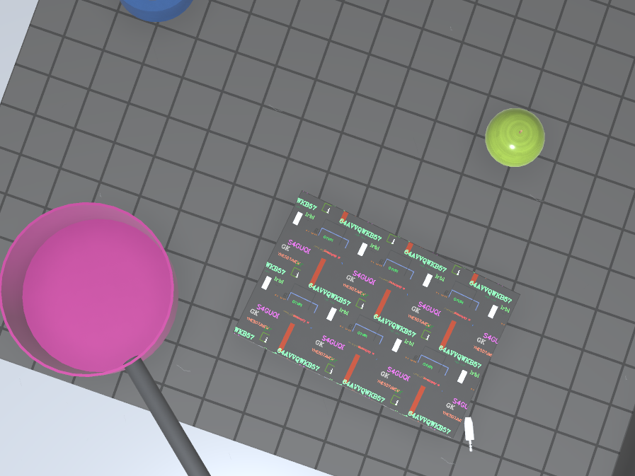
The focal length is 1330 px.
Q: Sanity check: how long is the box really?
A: I'd say 0.29 m.
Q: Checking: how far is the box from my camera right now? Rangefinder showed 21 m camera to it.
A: I think there's been a mix-up: it looks like 1.57 m, not 21 m.
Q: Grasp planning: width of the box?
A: 0.19 m
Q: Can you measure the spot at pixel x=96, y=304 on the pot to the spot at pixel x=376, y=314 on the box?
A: I'd say 0.34 m.
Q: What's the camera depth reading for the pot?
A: I'd estimate 1.62 m.
